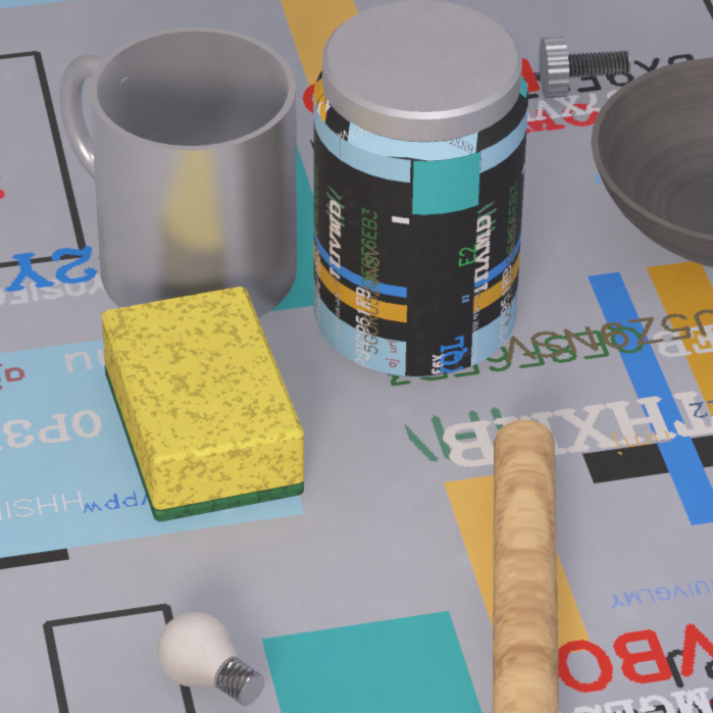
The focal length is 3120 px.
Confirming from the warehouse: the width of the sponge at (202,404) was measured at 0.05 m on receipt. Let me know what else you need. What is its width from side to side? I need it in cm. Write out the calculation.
Real span ≈ 5.0 cm, as given
Answer: 5.0 cm
